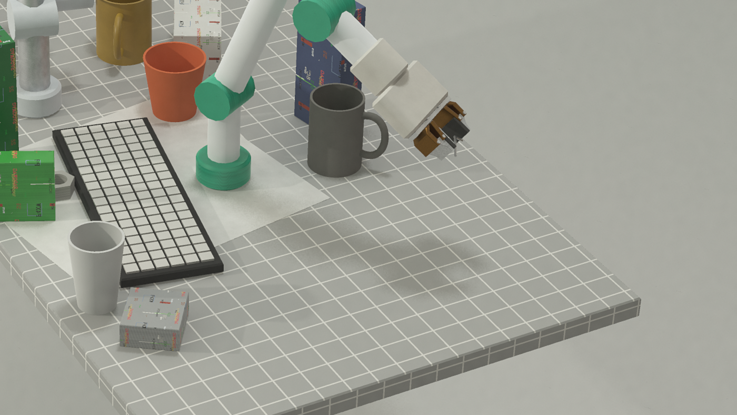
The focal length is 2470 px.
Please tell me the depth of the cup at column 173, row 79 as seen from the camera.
328 cm
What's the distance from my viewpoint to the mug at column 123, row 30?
342 cm
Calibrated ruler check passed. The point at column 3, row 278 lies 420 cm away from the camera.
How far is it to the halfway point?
210 cm
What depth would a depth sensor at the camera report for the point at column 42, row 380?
397 cm
